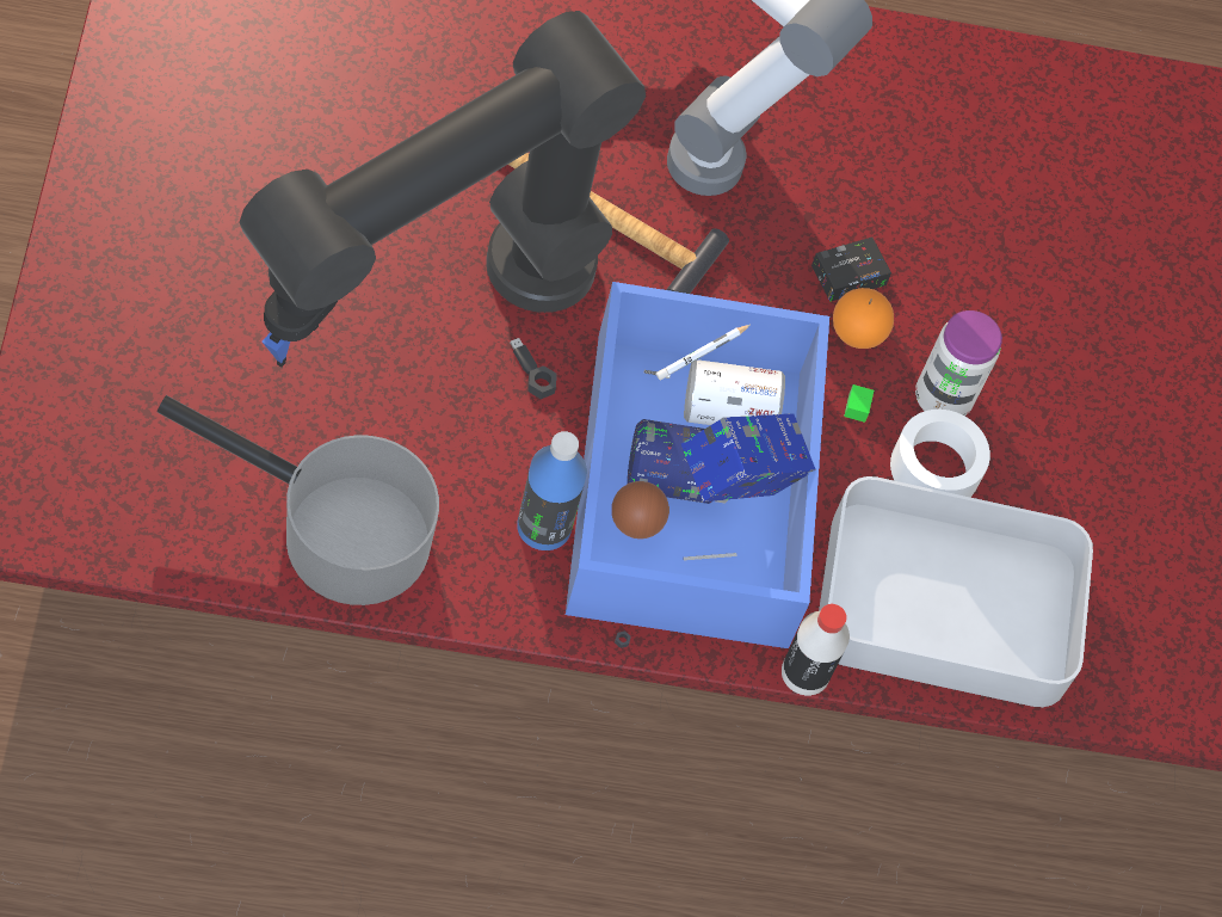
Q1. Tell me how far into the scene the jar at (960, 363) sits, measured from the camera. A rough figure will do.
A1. 3.2 metres

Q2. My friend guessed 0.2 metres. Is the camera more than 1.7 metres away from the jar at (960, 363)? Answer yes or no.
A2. yes

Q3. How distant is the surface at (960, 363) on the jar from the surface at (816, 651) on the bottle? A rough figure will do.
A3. 0.4 metres

